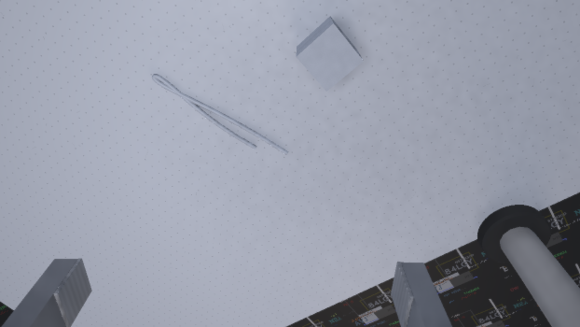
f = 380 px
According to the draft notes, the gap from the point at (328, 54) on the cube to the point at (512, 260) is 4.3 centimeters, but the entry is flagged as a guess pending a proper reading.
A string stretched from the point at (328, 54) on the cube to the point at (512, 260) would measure 35.5 centimeters.
